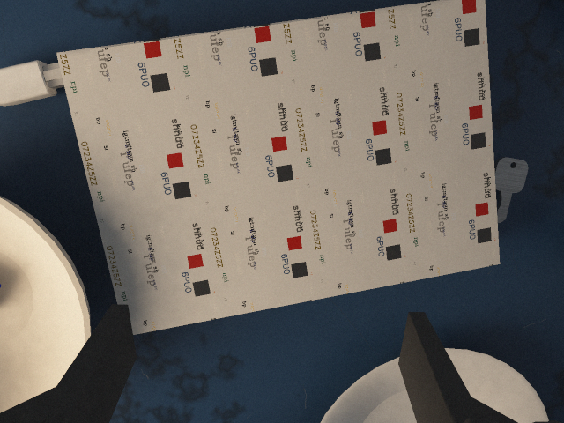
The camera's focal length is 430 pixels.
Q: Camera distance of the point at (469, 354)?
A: 10.9 in
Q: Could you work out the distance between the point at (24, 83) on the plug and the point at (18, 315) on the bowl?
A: 5.3 in
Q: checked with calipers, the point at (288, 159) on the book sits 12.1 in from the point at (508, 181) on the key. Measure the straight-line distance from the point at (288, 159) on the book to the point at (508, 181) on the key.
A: 12.1 in
